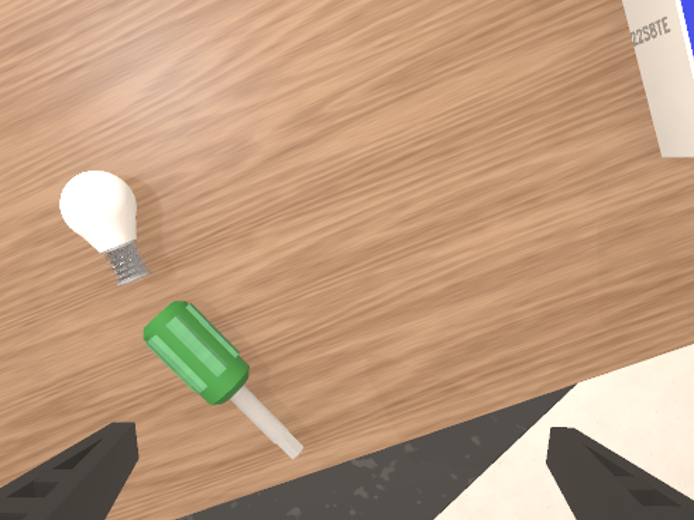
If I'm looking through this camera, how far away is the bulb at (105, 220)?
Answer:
approximately 18 centimetres
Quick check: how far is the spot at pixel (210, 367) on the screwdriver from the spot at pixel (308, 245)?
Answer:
approximately 6 centimetres
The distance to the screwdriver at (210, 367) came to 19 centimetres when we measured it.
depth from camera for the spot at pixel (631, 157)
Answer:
approximately 19 centimetres
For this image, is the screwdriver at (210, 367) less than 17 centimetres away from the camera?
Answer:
no
